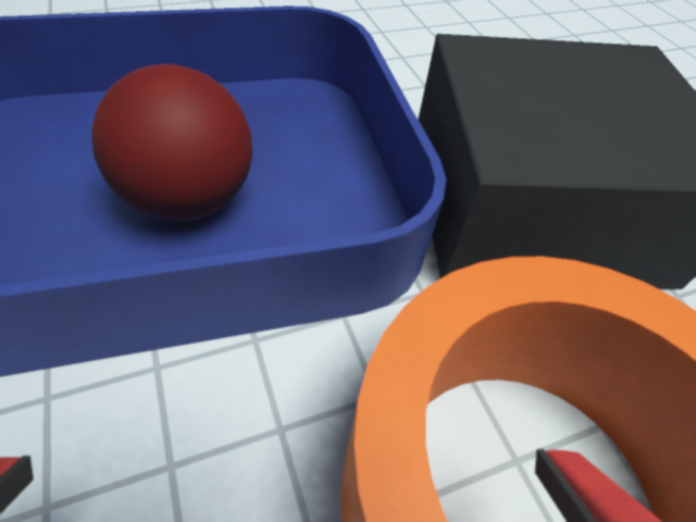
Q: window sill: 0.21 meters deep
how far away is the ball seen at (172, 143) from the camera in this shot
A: Around 0.153 meters.
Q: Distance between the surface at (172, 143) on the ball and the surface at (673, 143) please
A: Roughly 0.167 meters.
